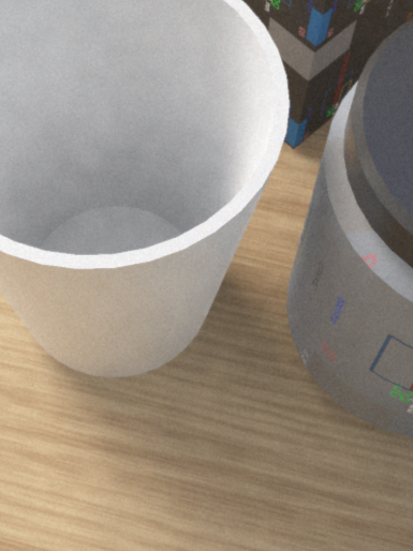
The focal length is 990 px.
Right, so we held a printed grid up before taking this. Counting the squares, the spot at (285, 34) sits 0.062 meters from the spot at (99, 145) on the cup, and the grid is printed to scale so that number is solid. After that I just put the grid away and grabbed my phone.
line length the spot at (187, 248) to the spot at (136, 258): 0.01 meters
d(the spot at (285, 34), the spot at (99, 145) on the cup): 0.062 meters
